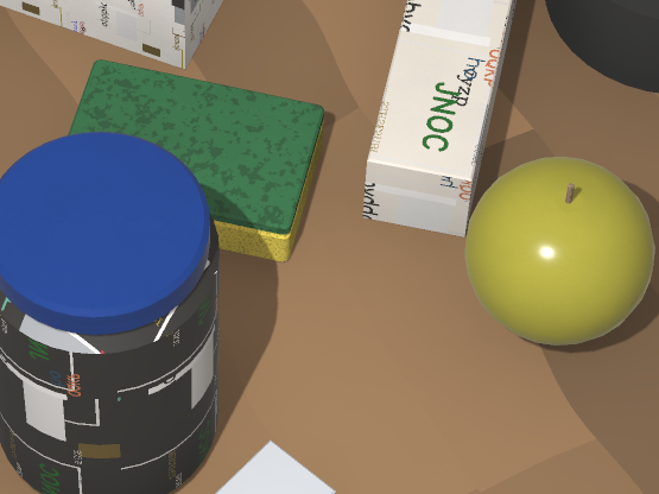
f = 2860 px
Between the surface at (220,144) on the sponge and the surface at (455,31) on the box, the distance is 0.11 m.
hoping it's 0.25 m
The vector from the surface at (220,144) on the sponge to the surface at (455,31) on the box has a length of 0.11 m.
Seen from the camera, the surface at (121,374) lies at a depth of 1 m.
